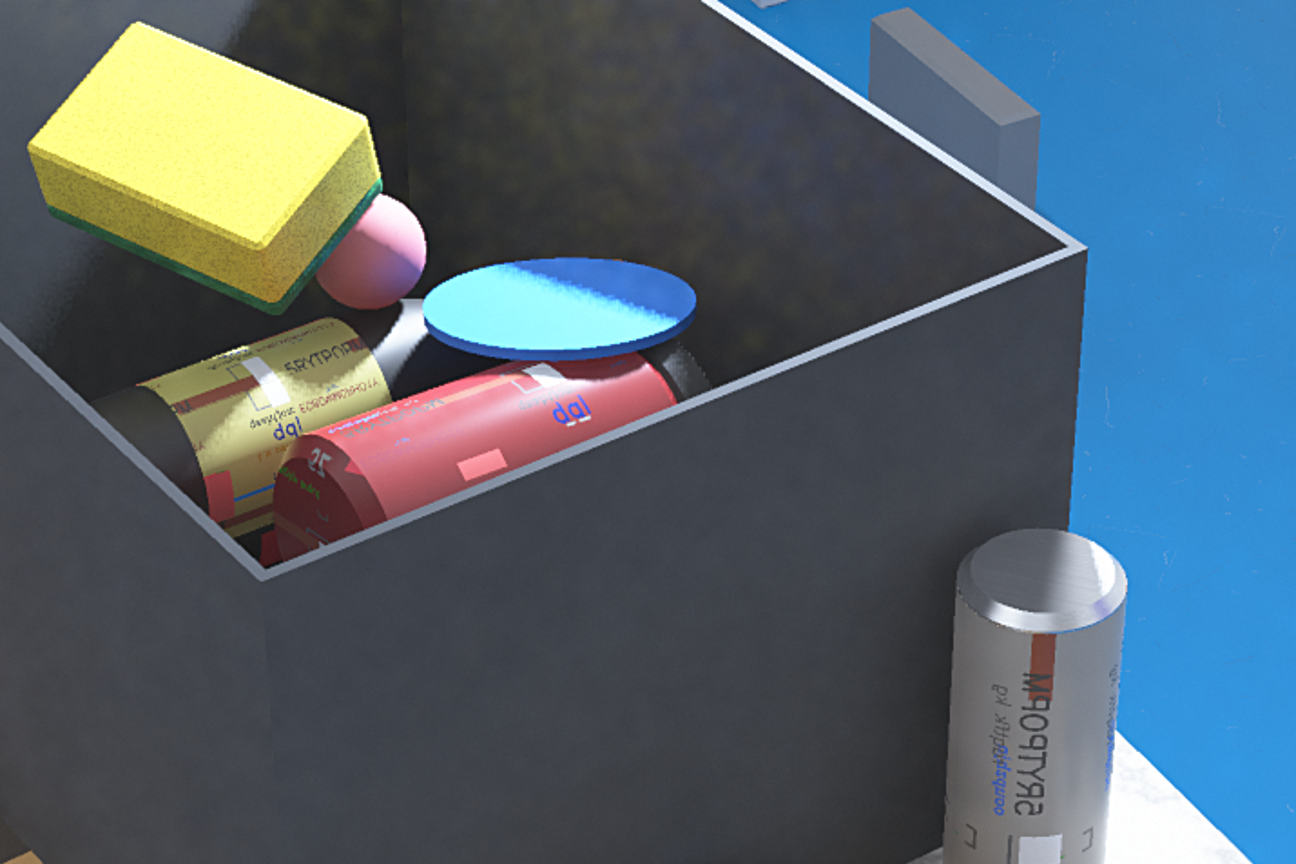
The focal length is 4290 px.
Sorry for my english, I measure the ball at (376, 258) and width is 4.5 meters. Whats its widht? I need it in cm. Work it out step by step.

4.5 meters can't be right, so I'll go by the picture.
Distance ≈ 146.6 cm
Edges: (344, 304), (414, 218)
Span in pixels = √((414 - 344)² + (304 - 218)²) = 111 px
Physical span = distance · span in pixels / focal length = 146.6 · 111 / 4290 = 3.8 cm
